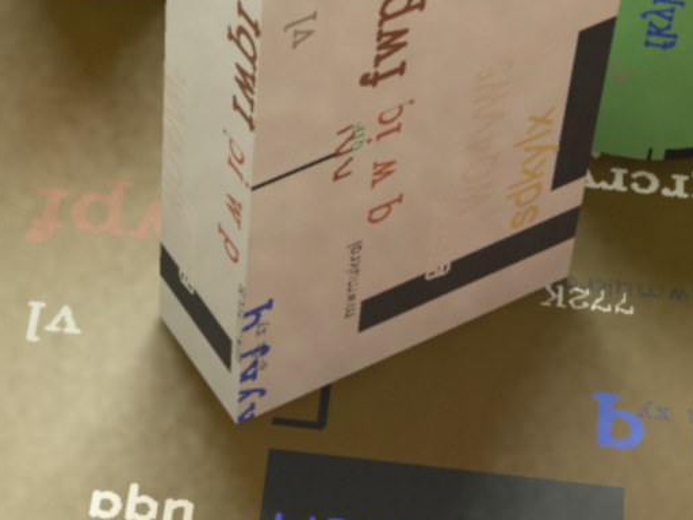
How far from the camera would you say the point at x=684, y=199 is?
Roughly 73cm.
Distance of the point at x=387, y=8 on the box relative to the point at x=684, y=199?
Around 15.9cm.
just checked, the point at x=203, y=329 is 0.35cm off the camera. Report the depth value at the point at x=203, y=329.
That 0.35cm doesn't fit this picture. I'd estimate 67.3cm.
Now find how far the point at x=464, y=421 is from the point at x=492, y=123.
~7.6cm
